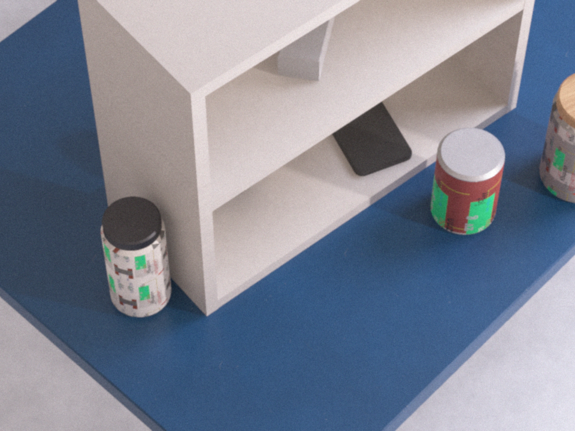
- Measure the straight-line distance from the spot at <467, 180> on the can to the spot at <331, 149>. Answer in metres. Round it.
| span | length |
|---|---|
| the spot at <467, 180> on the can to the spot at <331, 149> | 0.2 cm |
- Roughly 0.2 m. The 0.2 cm figure must have the wrong number or unit.
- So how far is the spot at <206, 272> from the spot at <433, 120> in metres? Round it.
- 0.4 m
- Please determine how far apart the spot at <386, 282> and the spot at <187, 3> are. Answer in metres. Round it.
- 0.4 m
